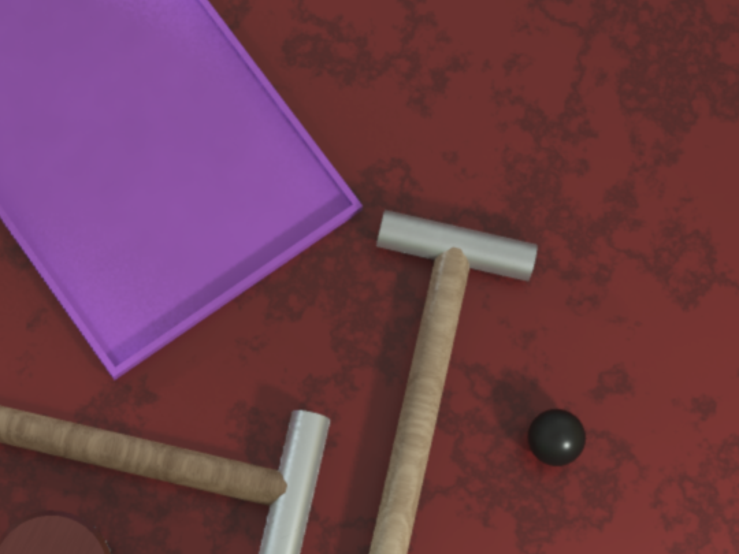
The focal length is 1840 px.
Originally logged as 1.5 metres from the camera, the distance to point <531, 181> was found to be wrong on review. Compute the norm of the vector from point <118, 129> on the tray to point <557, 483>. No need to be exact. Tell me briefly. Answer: The distance from point <118, 129> on the tray to point <557, 483> is 0.4 metres.
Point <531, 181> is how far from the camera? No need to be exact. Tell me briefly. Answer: Point <531, 181> is at a depth of 1.3 metres.
